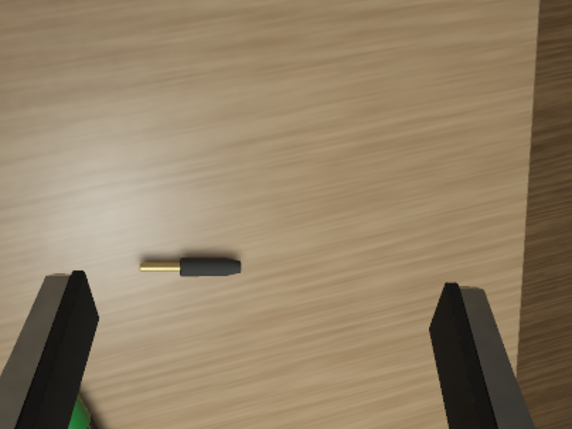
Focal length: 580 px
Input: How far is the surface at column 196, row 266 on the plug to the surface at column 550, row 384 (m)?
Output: 1.275 m
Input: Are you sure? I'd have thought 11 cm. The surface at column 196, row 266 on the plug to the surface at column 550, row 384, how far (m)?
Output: 1.275 m
